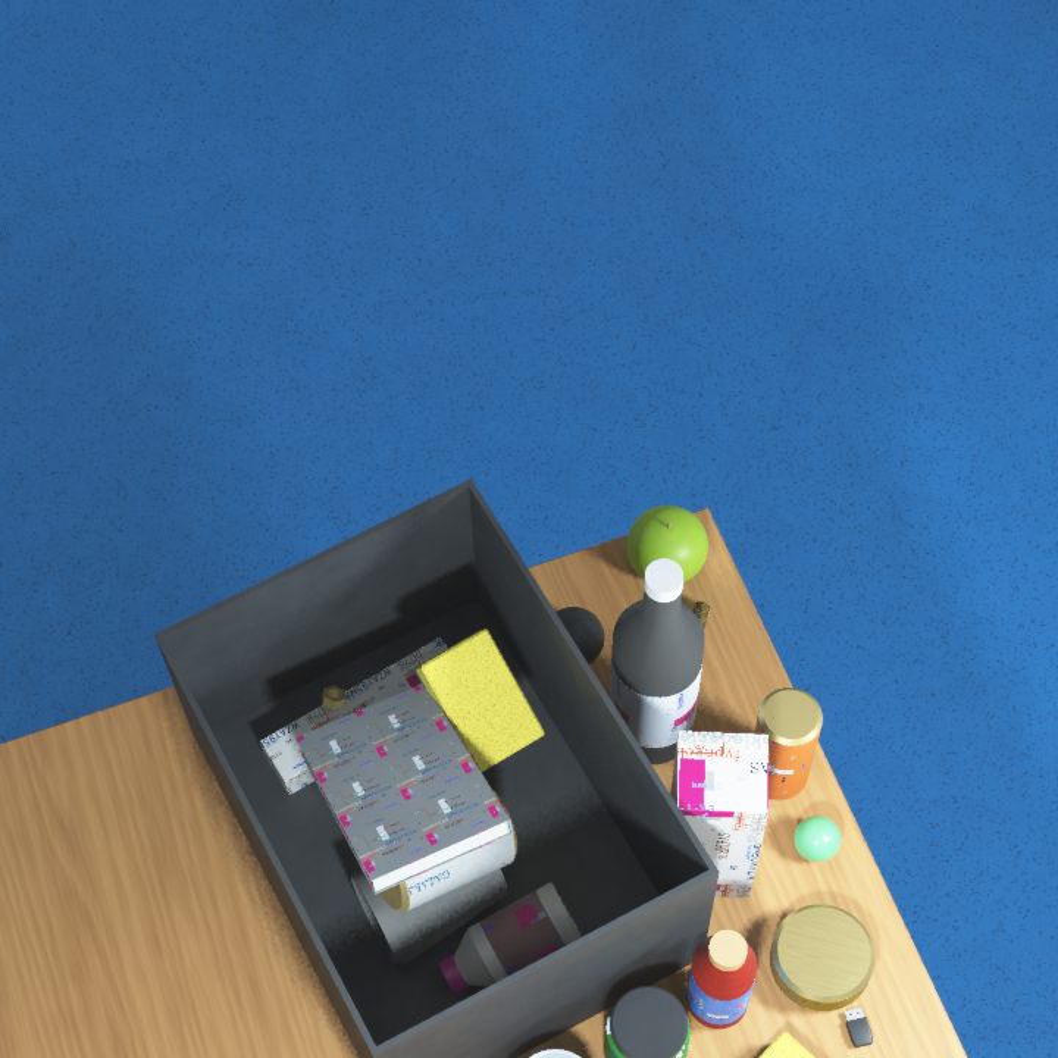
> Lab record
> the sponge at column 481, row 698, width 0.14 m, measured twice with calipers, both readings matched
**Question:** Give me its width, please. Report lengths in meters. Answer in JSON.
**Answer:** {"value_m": 0.14}

